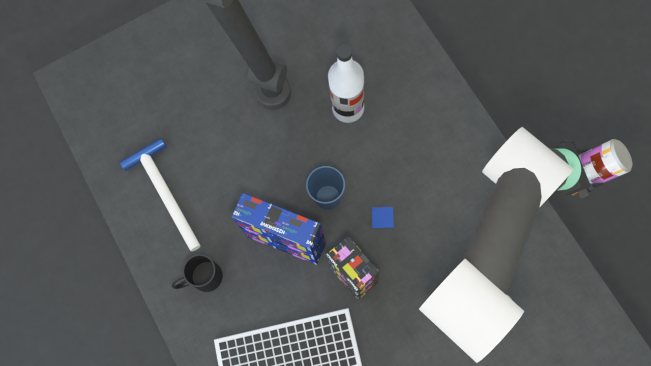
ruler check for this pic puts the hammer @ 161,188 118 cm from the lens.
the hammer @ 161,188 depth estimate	118 cm
